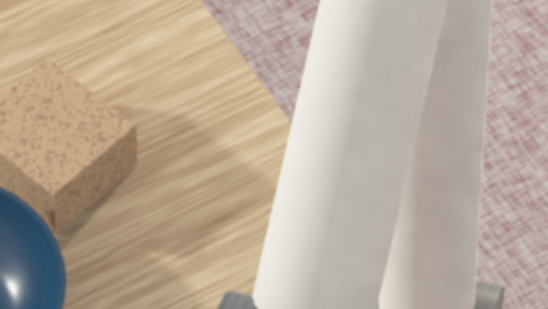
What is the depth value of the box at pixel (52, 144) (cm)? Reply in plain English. That's 212 centimetres.
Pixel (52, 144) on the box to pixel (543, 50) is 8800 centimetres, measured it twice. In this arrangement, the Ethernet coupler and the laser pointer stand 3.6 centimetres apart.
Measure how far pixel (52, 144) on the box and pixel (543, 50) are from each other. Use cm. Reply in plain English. That 8800 centimetres doesn't fit this picture. I'd estimate 92 centimetres.
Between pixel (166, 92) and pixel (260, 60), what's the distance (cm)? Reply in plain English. ~78 centimetres
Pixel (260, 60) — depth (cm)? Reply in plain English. Somewhere near 297 centimetres.
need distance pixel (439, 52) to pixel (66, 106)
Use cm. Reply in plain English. Around 50 centimetres.
